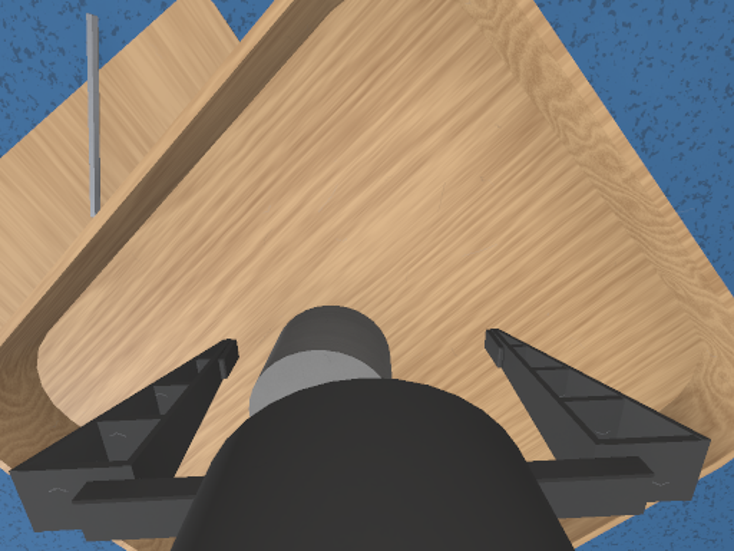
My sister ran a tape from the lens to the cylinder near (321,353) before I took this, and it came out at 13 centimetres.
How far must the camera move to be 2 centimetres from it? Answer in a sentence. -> Going by the figure you gave, it's 11 centimetres.
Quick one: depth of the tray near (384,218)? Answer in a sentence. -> Relative to the camera, the tray near (384,218) sits at a depth of 15 centimetres.
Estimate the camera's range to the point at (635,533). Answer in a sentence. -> The distance between the lens and the point at (635,533) is 21 centimetres.
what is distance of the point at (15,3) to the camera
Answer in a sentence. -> The camera sees the point at (15,3) at a depth of 14 centimetres.
